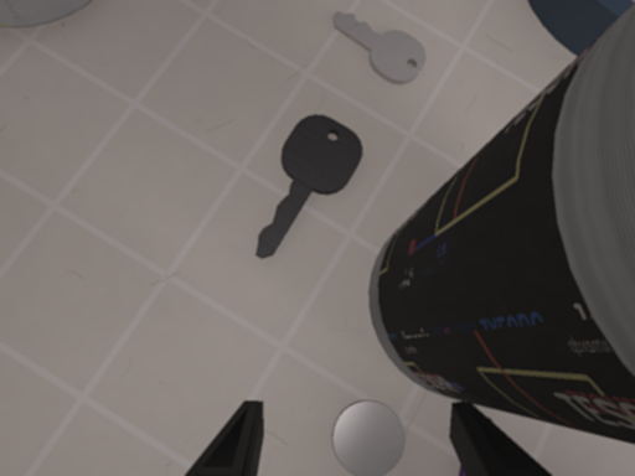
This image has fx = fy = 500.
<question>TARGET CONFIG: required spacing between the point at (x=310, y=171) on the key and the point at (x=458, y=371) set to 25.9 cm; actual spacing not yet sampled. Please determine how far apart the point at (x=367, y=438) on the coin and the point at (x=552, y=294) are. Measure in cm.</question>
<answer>10.9 cm</answer>
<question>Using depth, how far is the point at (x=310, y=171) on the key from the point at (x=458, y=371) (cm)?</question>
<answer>8.8 cm</answer>
